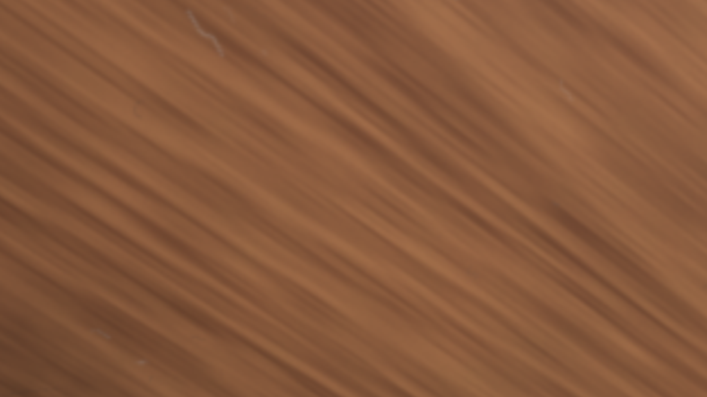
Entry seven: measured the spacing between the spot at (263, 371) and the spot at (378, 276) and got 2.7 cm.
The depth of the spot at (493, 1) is 15.2 cm.
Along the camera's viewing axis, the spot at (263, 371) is 17.1 cm out.
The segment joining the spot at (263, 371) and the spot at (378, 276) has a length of 2.7 cm.
